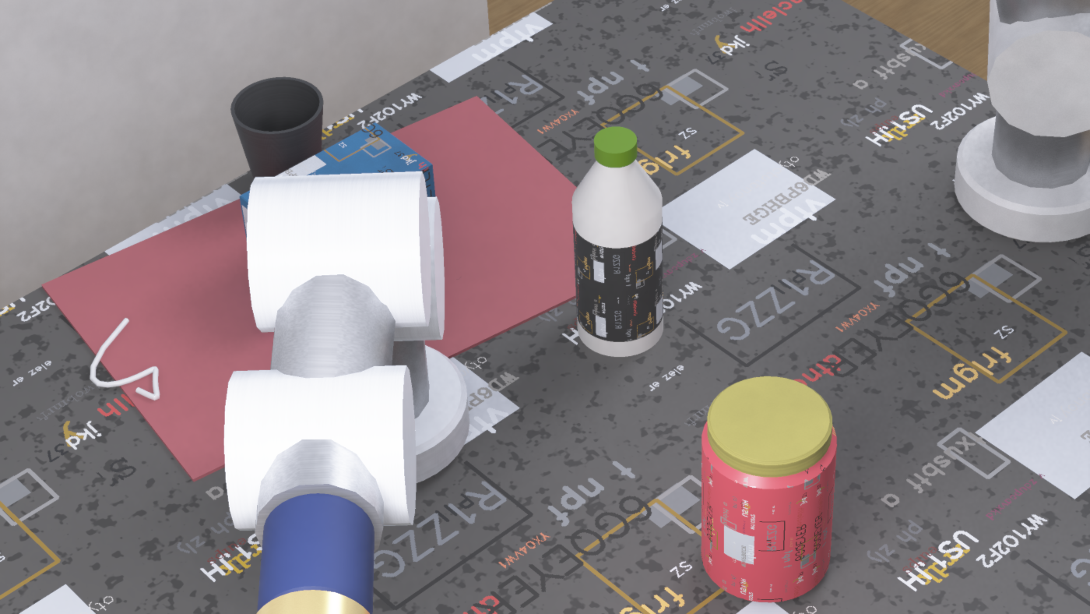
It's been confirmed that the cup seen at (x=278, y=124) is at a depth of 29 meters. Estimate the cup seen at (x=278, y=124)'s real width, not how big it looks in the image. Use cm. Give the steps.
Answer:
29 meters can't be right, so I'll go by the picture.
Depth ~ 185.3 cm
Endpoints: (240, 138), (322, 109)
Apparent span = sqrt((322 - 240)**2 + (138 - 109)**2) = 87 px
Focal length ~ 2400 px
Real span = depth * apparent span / focal length = 185.3 * 87 / 2400 = 6.7 cm
